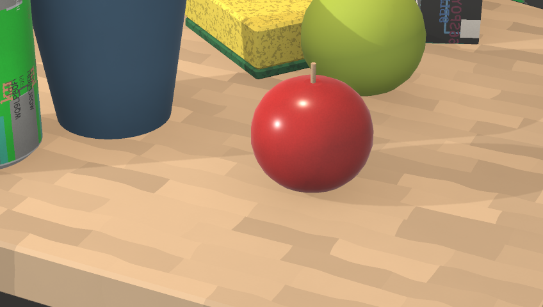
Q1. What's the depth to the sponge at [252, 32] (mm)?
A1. 744

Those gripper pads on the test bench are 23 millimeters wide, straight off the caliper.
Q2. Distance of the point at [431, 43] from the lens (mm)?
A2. 805

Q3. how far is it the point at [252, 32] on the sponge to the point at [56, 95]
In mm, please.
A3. 127

